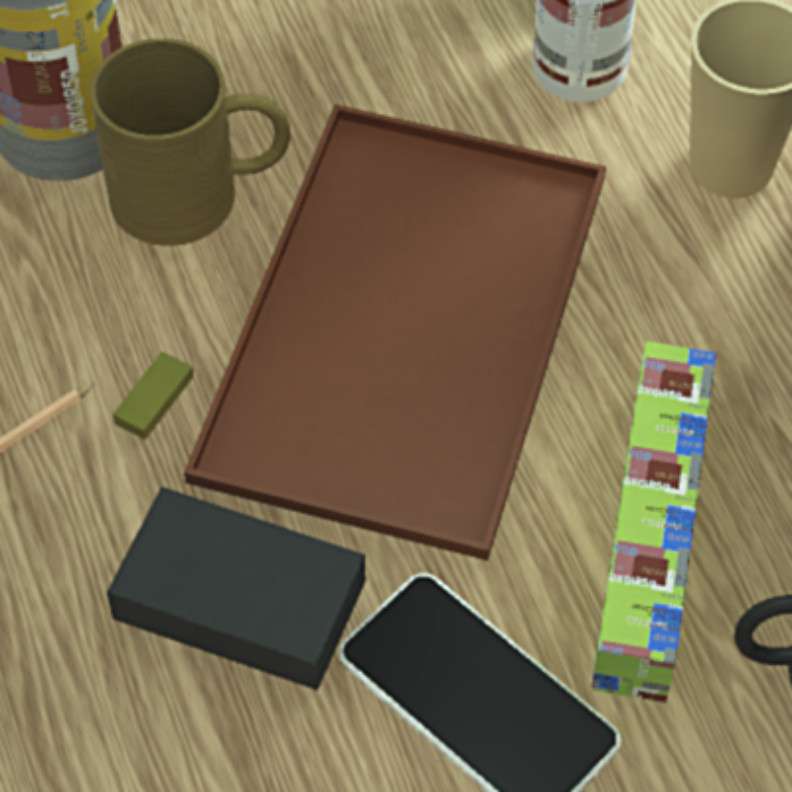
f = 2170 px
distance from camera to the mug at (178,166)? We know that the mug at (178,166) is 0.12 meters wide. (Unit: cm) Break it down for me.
Physical size ≈ 12.0 cm (from the question)
Endpoints: (95, 73), (234, 196)
Size in the image = √((234 − 95)² + (196 − 73)²) = 186 px
Depth = focal length × physical size ÷ size in the image = 2170 × 12.0 ÷ 186 = 140.0 cm
